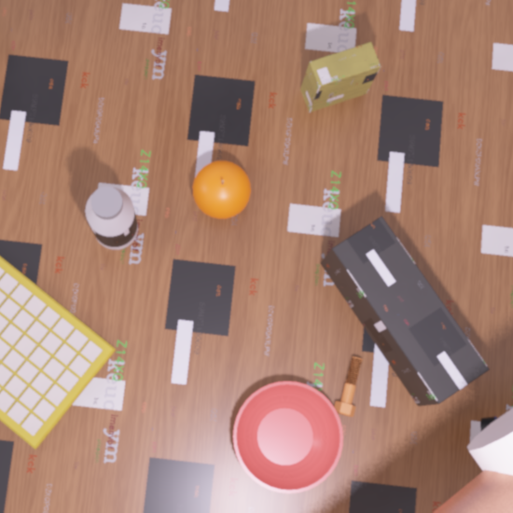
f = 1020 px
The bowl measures 10.9 cm across.
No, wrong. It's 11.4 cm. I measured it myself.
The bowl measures 11.4 cm across.
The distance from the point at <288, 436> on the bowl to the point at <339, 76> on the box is 38.9 cm.
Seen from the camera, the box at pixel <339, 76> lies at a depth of 107.8 cm.
